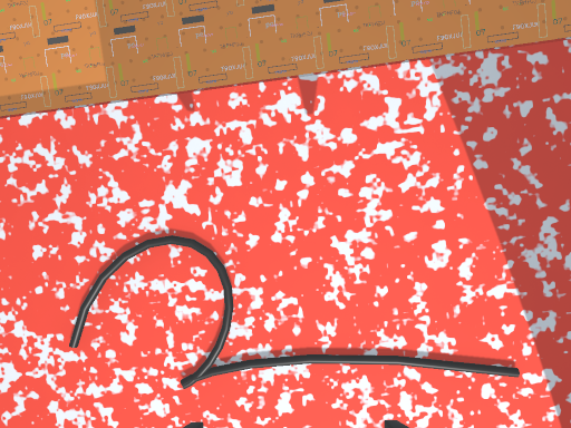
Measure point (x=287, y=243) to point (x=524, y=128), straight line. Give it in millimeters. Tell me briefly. approx 164 millimeters
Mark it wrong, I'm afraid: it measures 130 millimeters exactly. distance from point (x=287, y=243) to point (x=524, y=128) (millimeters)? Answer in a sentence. It's 130 millimeters, as stated.
